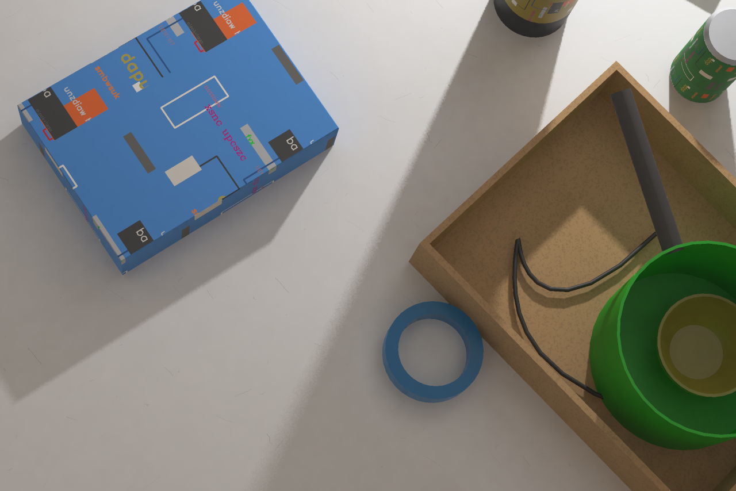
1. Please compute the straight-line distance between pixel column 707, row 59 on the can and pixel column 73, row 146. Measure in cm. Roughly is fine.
Approximately 67 cm
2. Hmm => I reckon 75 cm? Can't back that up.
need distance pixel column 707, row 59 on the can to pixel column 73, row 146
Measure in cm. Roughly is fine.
Approximately 67 cm
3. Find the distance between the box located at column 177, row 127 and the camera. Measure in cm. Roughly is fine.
Approximately 159 cm
